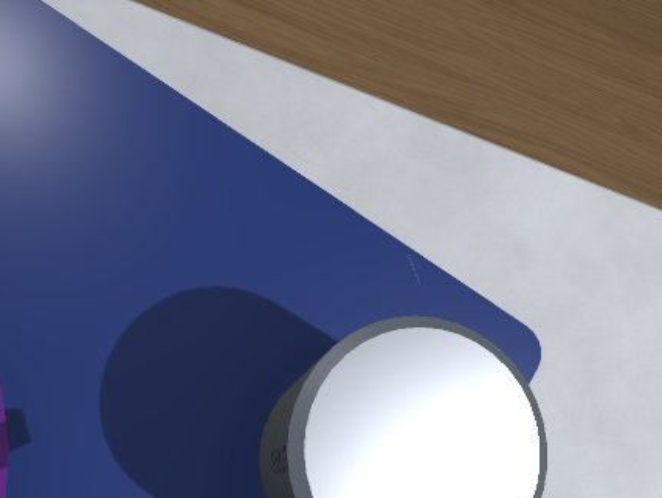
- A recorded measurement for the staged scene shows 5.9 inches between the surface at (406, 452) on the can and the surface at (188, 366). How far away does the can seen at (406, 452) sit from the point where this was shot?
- 9.8 inches
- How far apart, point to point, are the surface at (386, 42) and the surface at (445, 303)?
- 39.5 inches
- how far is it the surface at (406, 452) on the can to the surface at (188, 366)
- 5.9 inches
